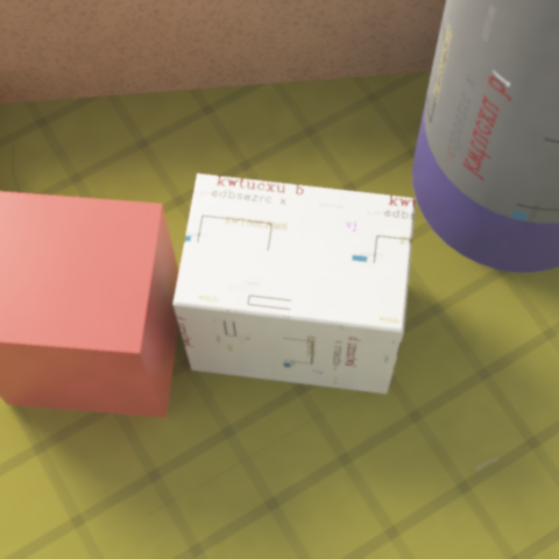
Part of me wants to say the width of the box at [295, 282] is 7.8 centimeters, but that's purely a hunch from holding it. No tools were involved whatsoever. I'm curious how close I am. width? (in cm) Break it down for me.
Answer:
Depth ≈ 30.8 cm
Endpoints: (179, 271), (405, 296)
Apparent span = √((405 - 179)² + (296 - 271)²) = 227 px
Focal length ≈ 1060 px
Physical span = depth · apparent span / focal length = 30.8 · 227 / 1060 = 6.6 cm
